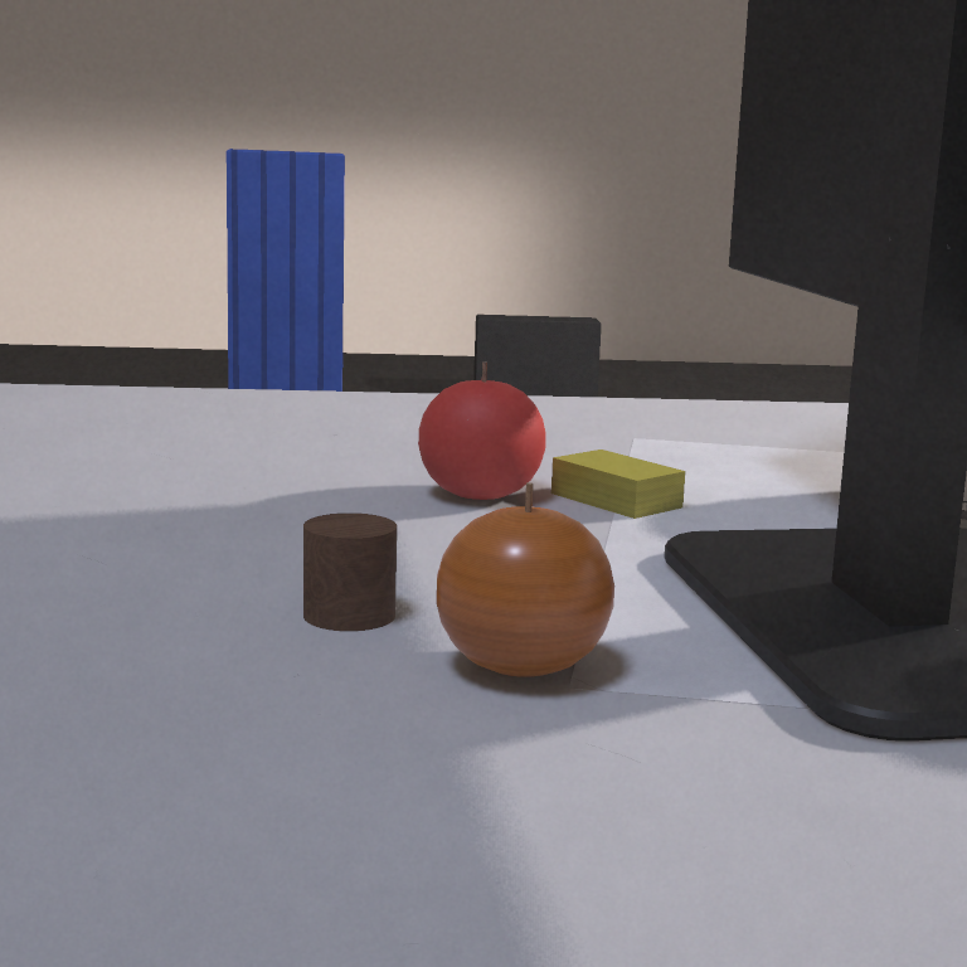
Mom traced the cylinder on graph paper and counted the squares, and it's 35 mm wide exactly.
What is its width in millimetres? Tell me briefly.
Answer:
Width-wise, the cylinder comes in at 35 mm.
